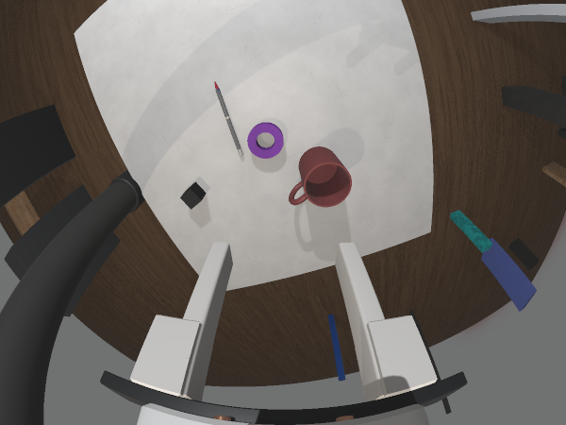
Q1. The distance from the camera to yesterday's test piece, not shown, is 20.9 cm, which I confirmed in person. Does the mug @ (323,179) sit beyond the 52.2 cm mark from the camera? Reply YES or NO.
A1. NO.

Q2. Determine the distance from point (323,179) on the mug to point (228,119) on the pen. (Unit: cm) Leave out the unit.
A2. 20.8

